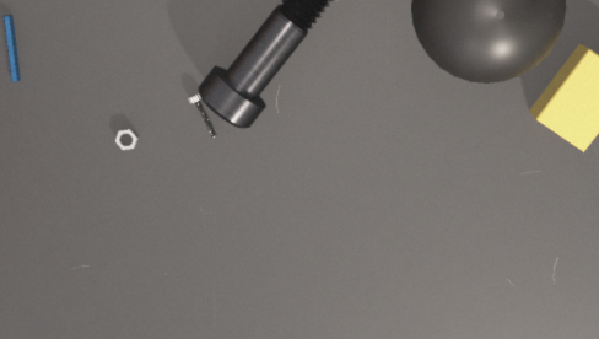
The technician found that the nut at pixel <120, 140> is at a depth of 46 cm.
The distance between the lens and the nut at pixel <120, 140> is 46 cm.
